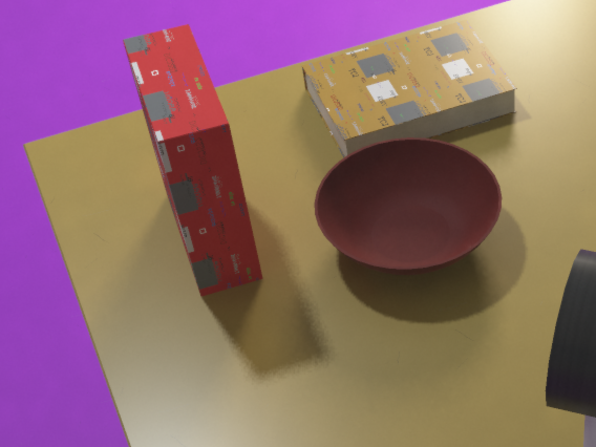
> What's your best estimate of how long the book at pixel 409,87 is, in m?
Around 0.209 m, longest side.
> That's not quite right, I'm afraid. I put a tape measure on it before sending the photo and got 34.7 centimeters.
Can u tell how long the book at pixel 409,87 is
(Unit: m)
0.347 m.
